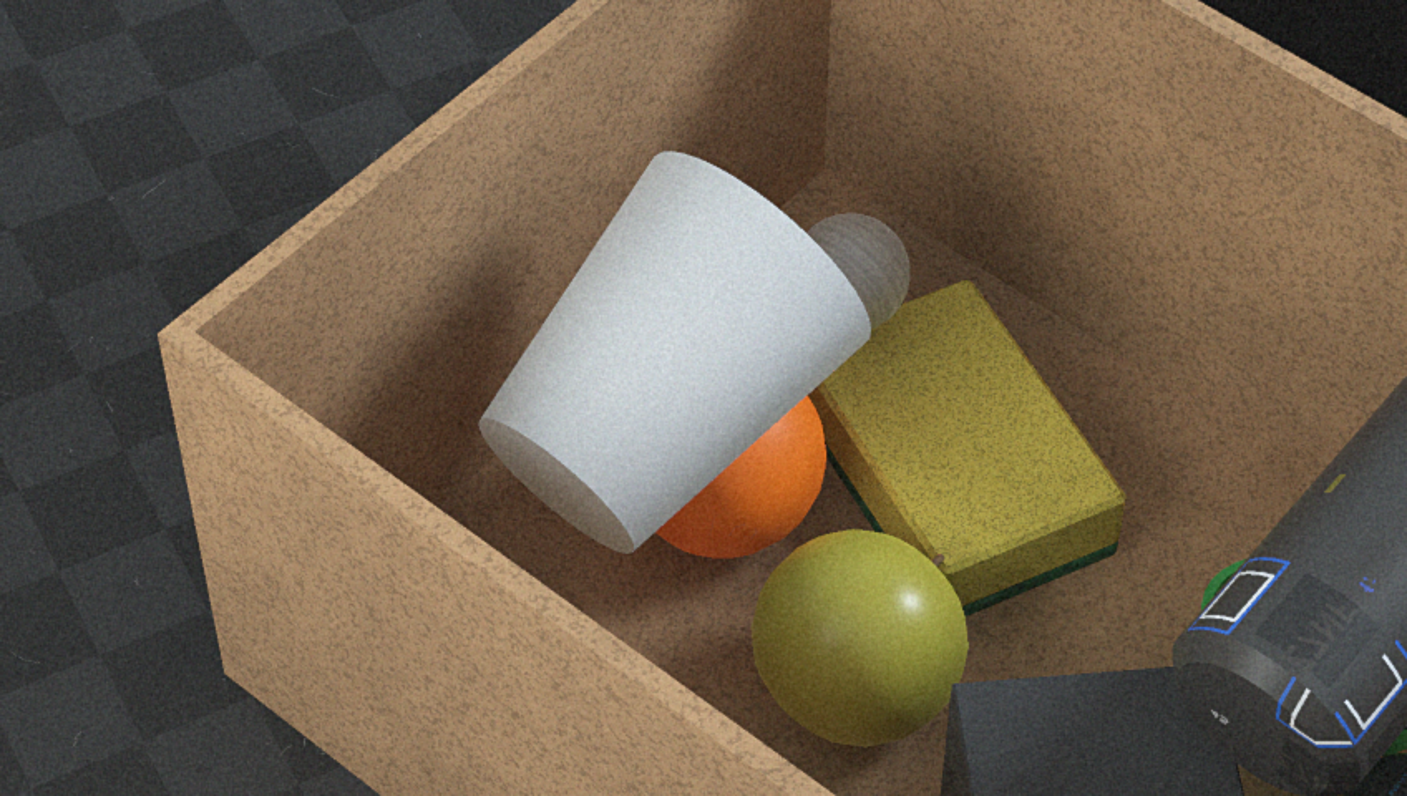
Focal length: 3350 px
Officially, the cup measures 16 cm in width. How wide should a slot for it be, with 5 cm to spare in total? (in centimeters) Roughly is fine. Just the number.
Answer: 21
